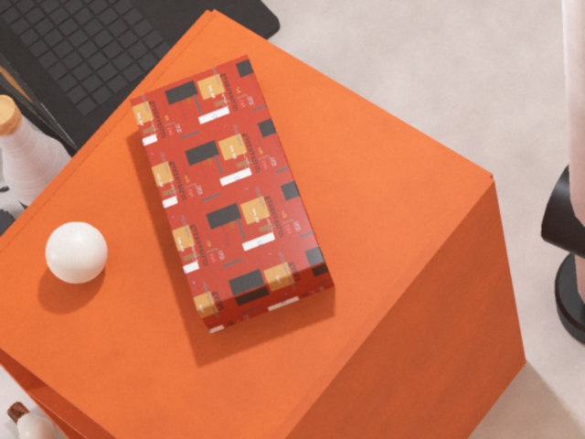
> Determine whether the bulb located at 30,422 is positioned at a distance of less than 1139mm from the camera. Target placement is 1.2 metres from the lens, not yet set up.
No
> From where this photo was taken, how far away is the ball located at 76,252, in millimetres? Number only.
1084
